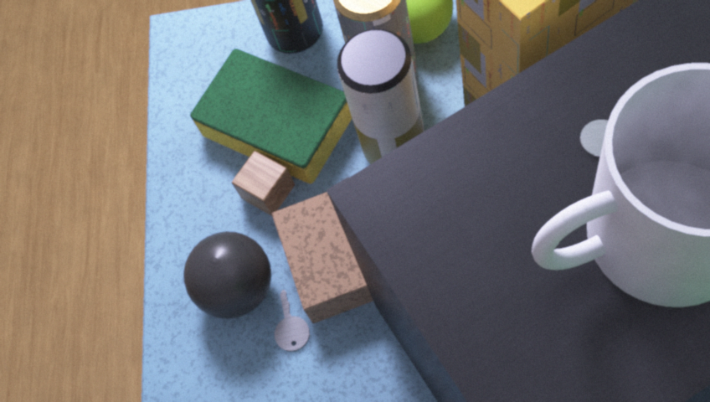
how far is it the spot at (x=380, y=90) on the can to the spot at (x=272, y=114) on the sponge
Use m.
Going straight from the spot at (x=380, y=90) on the can to the spot at (x=272, y=114) on the sponge covers 0.145 meters.

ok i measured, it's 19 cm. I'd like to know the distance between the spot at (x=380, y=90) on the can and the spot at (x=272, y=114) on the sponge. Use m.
Measured in 3D, the distance from the spot at (x=380, y=90) on the can to the spot at (x=272, y=114) on the sponge is 0.19 meters.

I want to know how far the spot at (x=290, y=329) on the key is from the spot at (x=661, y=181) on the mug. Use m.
As the crow flies, the spot at (x=290, y=329) on the key to the spot at (x=661, y=181) on the mug is 0.427 meters.

